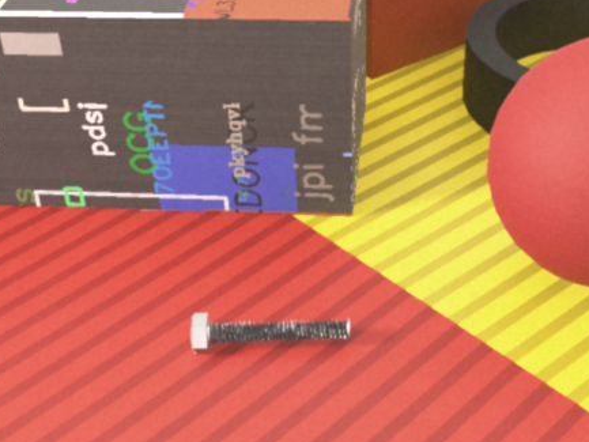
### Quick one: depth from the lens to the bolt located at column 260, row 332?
26 cm.

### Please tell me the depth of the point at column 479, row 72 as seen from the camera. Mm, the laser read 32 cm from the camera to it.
32 cm.

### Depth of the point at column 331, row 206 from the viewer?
29 cm.

